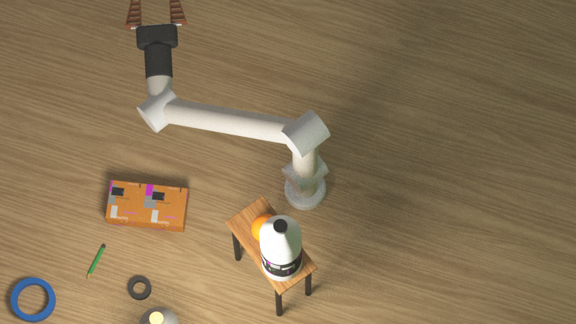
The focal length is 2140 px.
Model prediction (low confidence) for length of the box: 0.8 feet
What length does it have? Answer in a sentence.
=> I'd say 0.6 feet.
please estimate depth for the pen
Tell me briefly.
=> Depth: 16.3 feet.
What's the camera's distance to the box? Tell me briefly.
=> Maybe 16.3 feet.
